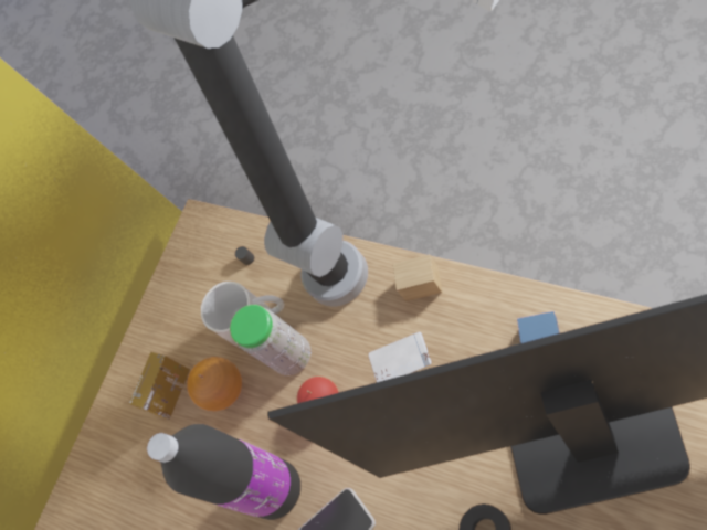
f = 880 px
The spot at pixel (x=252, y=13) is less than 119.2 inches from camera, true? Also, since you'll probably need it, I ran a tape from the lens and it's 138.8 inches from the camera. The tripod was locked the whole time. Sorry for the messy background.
no
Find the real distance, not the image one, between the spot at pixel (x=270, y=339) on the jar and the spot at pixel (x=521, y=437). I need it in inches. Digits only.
19.7
